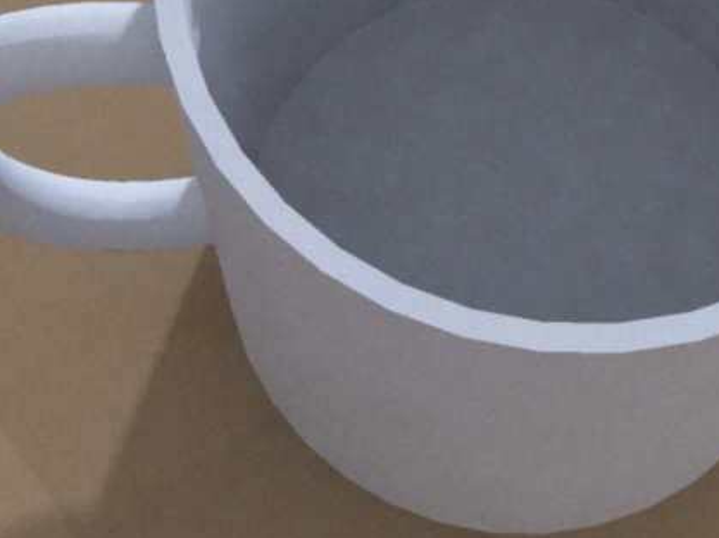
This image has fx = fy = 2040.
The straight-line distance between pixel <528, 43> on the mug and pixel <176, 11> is 11.8 cm.
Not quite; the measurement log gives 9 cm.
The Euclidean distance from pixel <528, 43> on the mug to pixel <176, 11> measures 9 cm.
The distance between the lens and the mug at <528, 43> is 24.7 cm.
